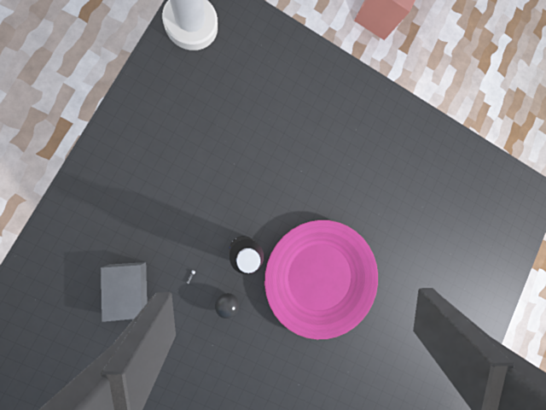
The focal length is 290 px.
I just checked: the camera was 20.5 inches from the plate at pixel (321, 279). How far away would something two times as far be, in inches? Going by the figure you gave, it's 41 inches.
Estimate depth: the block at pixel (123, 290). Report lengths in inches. The camera is 17.5 inches from the block at pixel (123, 290).
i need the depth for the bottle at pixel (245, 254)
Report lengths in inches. The depth is 14.8 inches.
